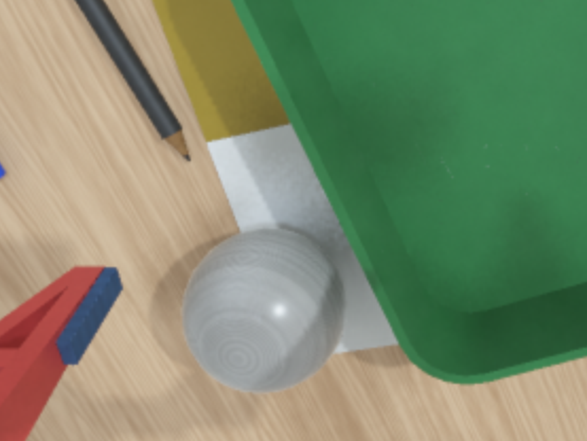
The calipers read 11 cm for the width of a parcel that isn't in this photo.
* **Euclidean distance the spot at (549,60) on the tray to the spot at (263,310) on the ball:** 13.1 cm
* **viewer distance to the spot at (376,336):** 29.8 cm
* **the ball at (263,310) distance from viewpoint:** 23.8 cm
